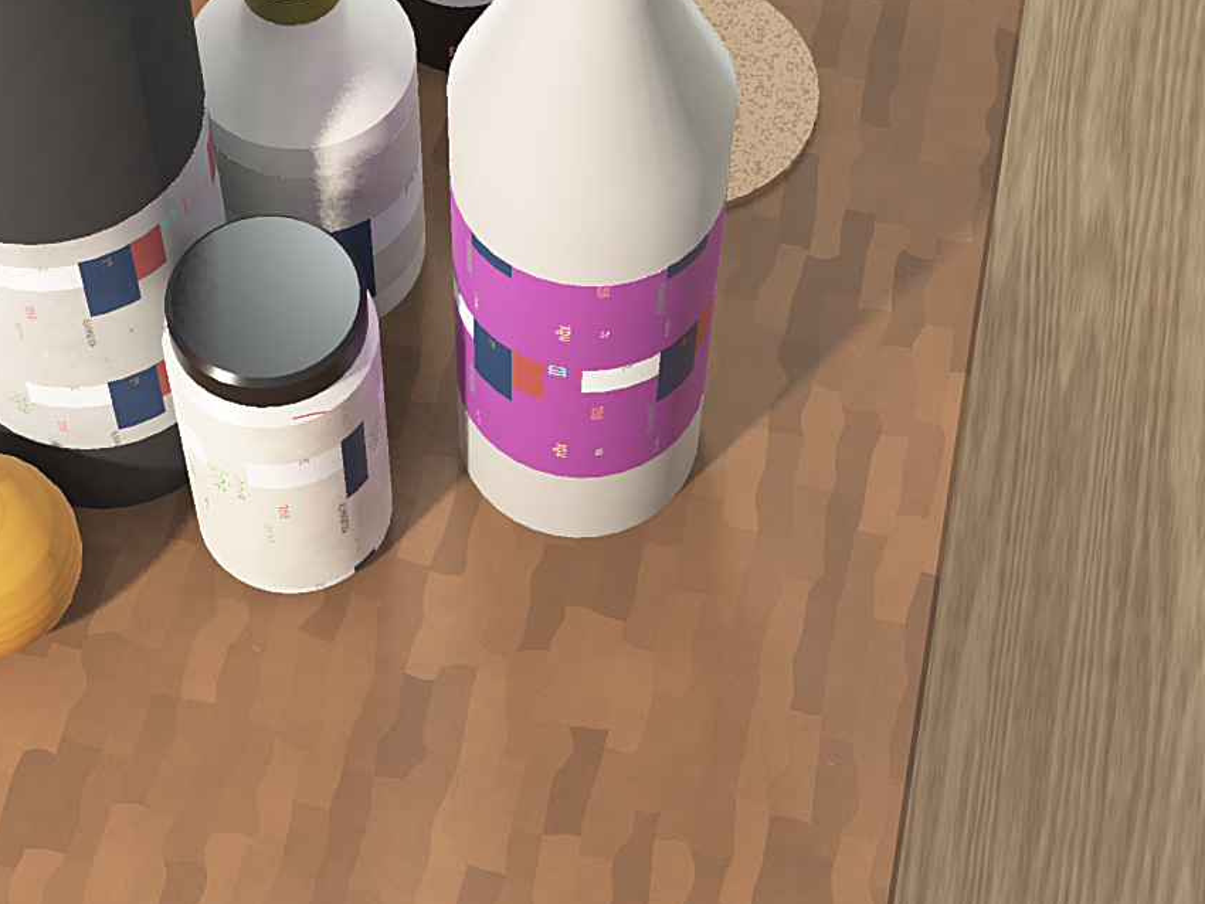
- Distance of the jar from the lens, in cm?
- 76.3 cm.
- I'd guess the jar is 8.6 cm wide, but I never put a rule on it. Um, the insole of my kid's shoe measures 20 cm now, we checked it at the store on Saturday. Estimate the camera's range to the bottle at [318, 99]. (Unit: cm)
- 81.8 cm from the camera.
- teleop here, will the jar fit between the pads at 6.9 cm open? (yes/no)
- Yes.
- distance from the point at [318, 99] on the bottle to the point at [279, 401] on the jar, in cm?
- They're about 10.1 cm apart.
